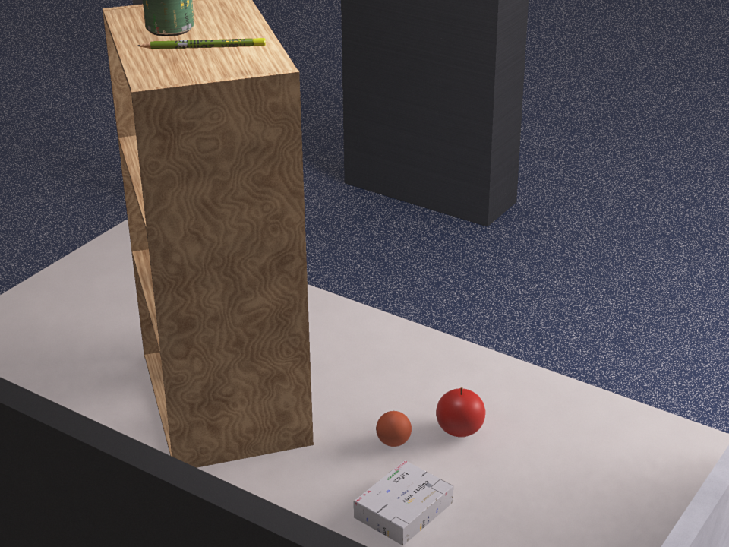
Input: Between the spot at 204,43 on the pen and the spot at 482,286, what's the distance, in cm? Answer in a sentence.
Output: The distance is about 201.1 cm.
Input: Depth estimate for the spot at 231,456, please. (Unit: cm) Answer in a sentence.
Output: It's about 152.7 cm away.
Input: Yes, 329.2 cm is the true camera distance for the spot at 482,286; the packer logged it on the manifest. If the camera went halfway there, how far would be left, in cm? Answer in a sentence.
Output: That would be 164.6 cm.
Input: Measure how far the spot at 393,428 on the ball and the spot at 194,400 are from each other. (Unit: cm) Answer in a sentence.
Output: It comes to 23.8 cm.
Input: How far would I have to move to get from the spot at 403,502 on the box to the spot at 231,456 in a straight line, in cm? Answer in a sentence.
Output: It comes to 22.7 cm.
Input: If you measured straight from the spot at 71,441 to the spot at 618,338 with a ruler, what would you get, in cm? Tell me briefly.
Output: Straight line: 239.5 cm.
